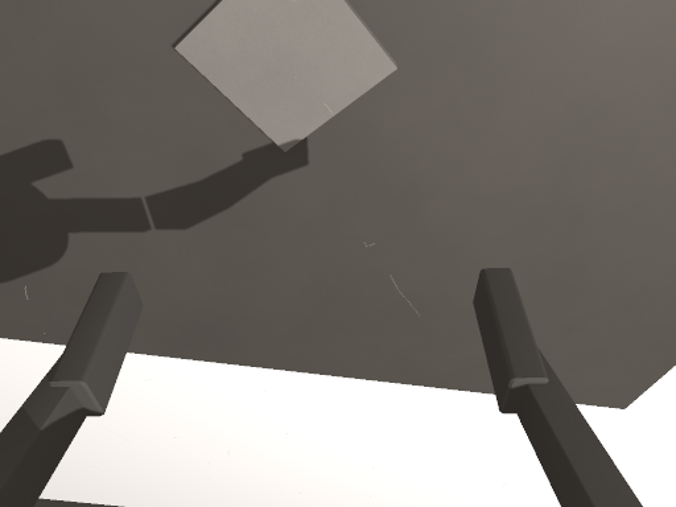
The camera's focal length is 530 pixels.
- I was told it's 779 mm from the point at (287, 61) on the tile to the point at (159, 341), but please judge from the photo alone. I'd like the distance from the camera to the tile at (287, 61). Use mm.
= 183
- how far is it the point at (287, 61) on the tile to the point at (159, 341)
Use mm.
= 191
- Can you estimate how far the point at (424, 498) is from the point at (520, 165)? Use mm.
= 360
